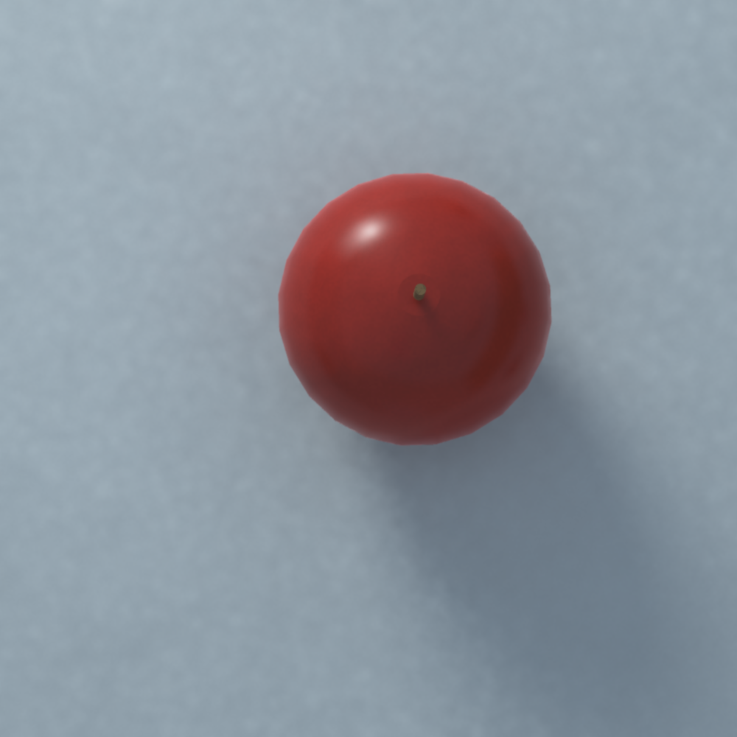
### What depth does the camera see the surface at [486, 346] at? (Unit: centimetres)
35 cm

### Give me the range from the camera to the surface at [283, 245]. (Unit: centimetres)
41 cm

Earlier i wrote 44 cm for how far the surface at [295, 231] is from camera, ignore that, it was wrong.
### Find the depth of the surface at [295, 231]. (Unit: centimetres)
41 cm

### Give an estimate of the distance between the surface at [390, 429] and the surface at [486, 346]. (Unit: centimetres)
3 cm

